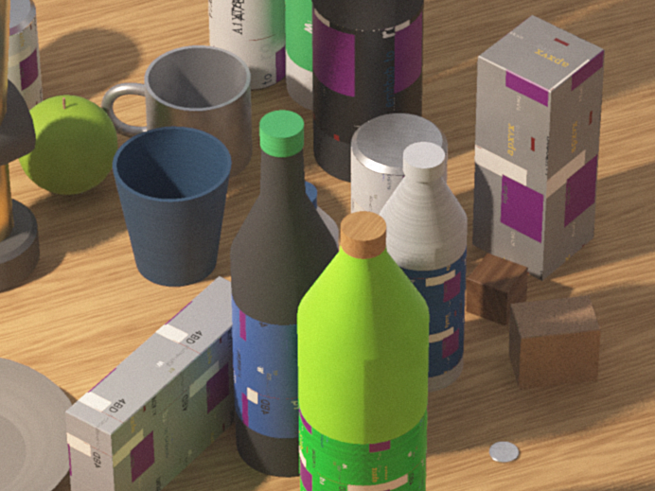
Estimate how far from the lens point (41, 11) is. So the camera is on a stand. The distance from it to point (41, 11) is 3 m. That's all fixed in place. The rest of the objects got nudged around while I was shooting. 3 m
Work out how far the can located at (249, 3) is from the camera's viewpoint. 2.85 m
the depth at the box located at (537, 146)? 2.65 m
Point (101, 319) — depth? 2.7 m
